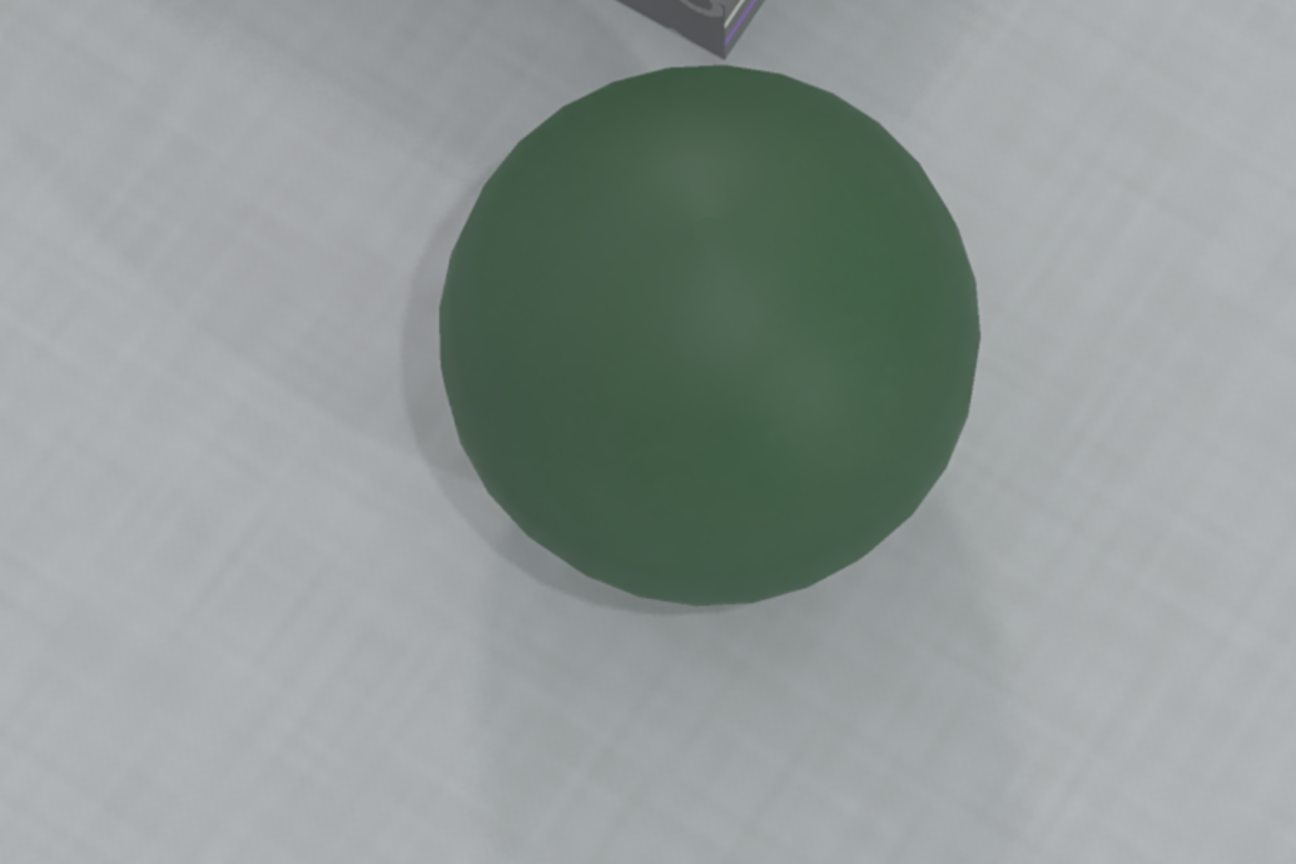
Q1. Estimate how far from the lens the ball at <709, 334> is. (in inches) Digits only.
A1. 14.8

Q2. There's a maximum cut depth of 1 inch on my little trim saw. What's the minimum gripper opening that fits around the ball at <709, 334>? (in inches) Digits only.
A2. 2.2

